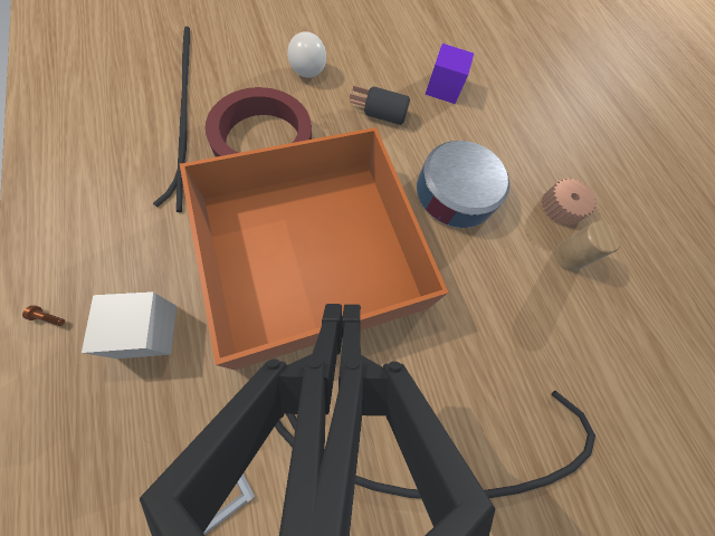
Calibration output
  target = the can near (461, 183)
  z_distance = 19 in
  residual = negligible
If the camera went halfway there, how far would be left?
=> 9.5 in
